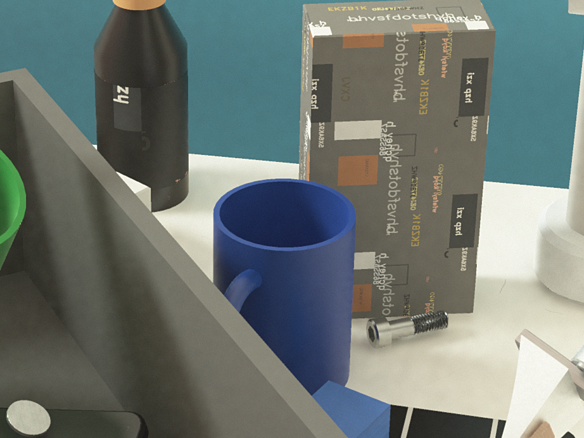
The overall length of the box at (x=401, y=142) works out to 17 centimetres.
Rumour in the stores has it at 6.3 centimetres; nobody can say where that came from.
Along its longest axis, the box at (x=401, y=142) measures 17 centimetres.
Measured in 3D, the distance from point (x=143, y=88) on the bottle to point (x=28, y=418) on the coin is 27.2 centimetres.
